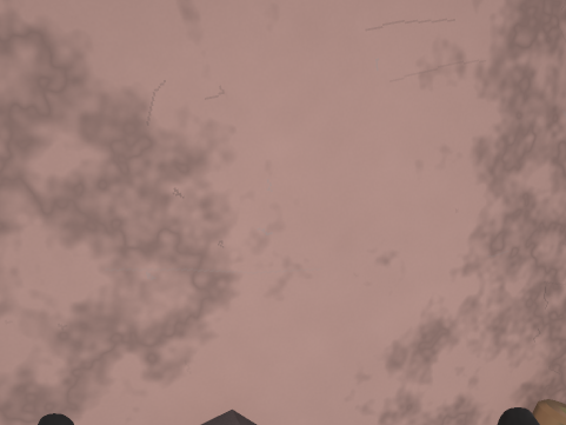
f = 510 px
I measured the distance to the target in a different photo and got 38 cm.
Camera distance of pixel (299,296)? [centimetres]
around 15.2cm

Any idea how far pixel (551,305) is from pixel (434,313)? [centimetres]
around 5.2cm

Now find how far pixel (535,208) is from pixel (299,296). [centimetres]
around 8.9cm

